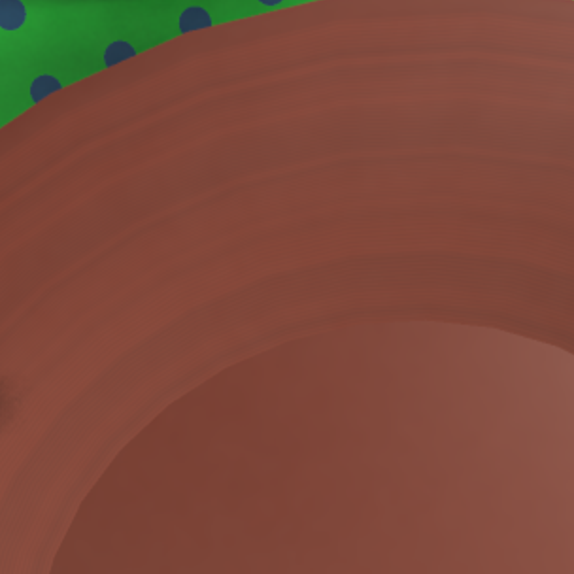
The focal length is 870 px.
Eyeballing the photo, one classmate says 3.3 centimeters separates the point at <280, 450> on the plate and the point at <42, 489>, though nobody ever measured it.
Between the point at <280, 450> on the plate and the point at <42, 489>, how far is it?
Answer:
4 centimeters
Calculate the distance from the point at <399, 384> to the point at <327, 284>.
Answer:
2.2 centimeters
